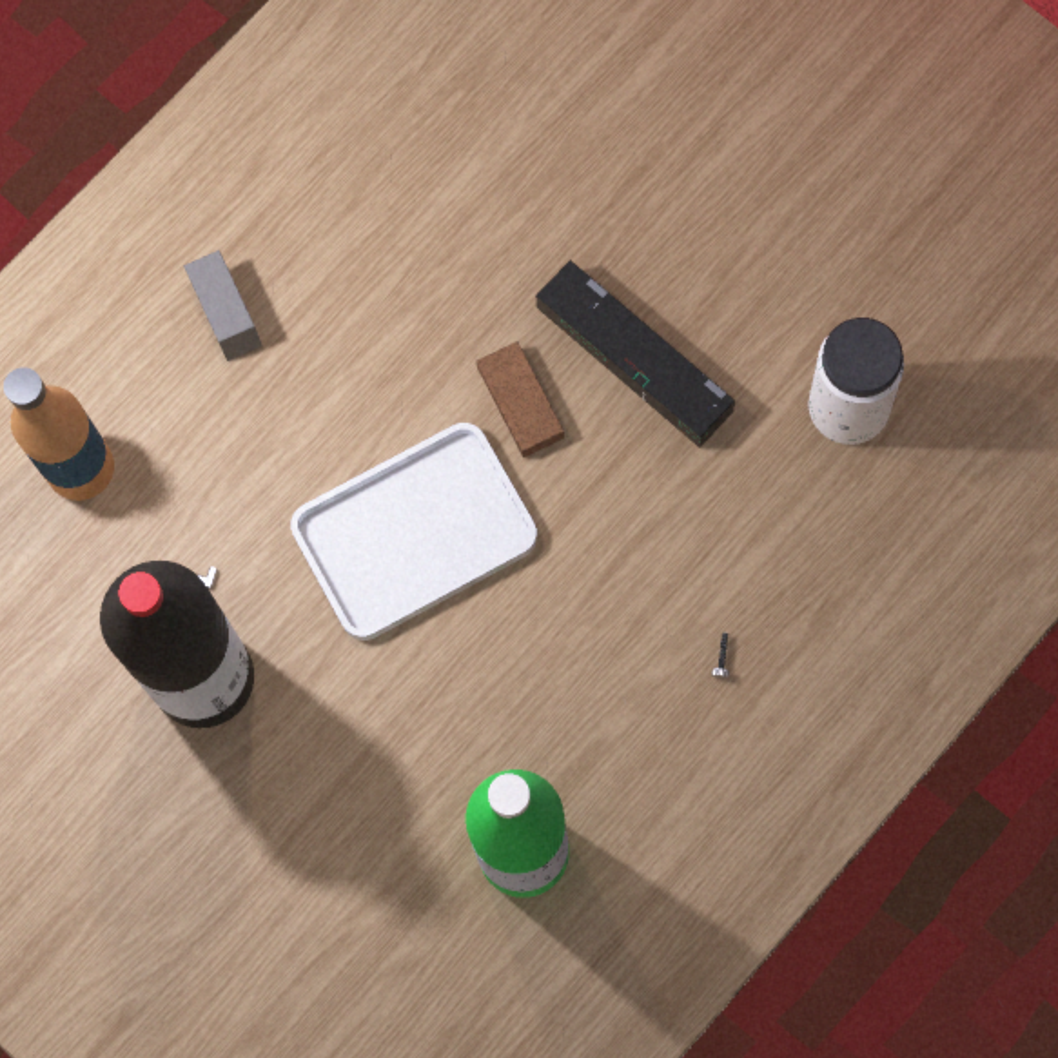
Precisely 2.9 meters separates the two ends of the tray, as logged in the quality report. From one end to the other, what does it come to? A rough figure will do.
I think there's been a mix-up: it looks like 0.2 meters, not 2.9 meters.

